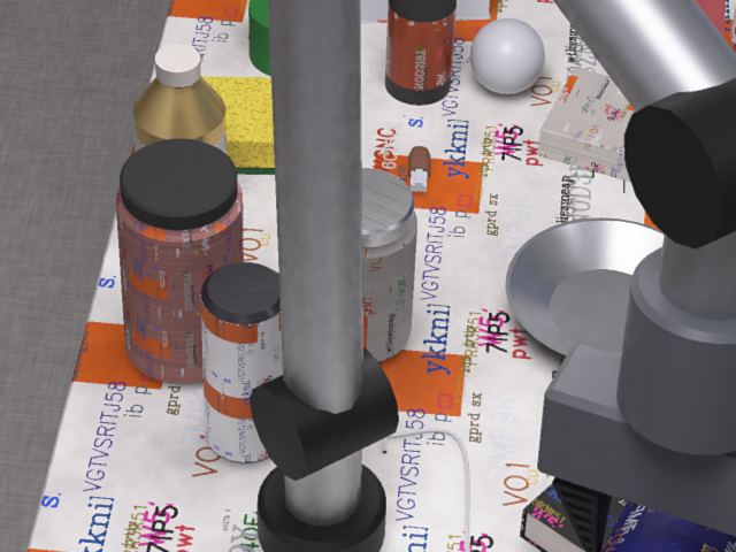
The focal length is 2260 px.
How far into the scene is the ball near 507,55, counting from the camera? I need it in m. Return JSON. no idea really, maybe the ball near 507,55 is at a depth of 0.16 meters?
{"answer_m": 1.67}

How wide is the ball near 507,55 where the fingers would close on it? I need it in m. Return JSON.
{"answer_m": 0.05}

